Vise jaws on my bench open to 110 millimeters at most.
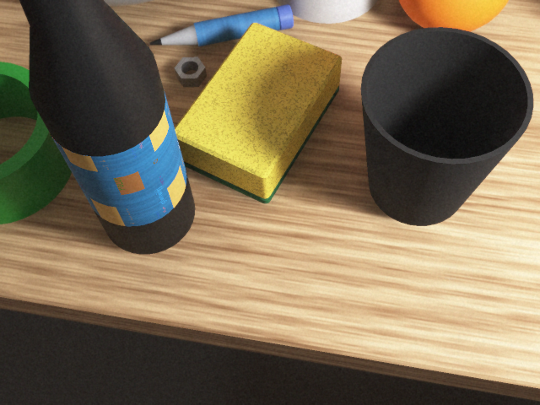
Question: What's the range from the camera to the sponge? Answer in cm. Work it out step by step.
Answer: Physical span ≈ 7.6 cm
Edge pixels: (211, 79), (308, 139)
Apparent span = √((308 - 211)² + (139 - 79)²) = 114 px
Focal length ≈ 670 px
Depth = focal length × physical span / apparent span = 670 × 7.6 / 114 = 44.7 cm
